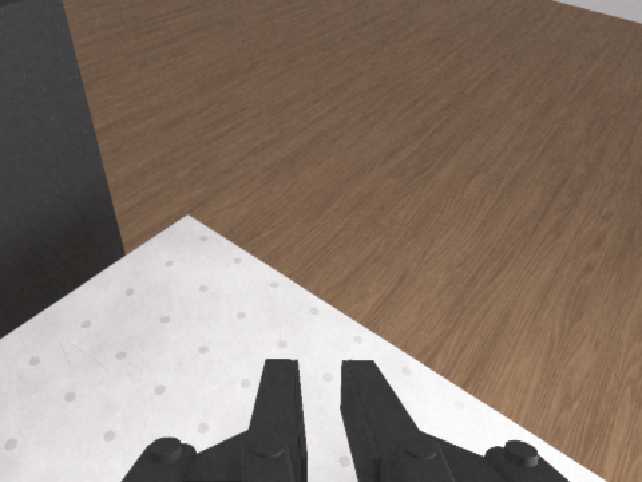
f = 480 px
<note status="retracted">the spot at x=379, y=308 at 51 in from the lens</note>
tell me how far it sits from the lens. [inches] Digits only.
58
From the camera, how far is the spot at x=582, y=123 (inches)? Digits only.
98
